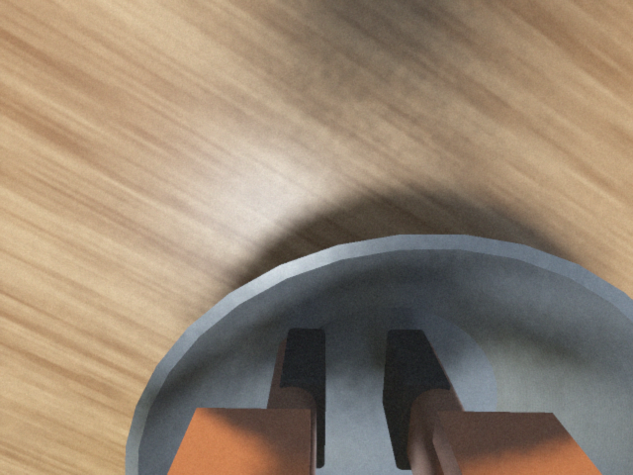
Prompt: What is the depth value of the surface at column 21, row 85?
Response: Close to 9.2 cm.

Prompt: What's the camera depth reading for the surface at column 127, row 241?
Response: It's 10.3 cm away.

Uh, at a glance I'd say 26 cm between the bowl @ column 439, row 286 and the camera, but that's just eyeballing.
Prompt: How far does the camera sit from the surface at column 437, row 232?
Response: 10.2 cm, roughly.

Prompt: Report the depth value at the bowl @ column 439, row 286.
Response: It's about 9.4 cm away.

